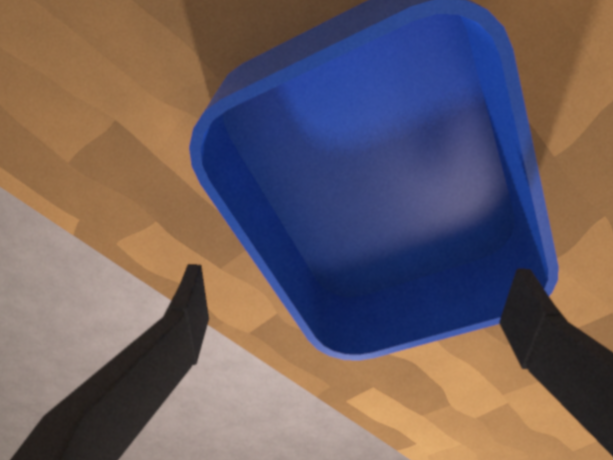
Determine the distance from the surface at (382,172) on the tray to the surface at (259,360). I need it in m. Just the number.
1.139

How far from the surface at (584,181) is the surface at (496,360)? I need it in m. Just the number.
0.12

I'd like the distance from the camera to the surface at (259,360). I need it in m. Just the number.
1.246

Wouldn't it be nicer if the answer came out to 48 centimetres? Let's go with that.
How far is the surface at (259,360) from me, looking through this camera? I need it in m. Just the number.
1.246

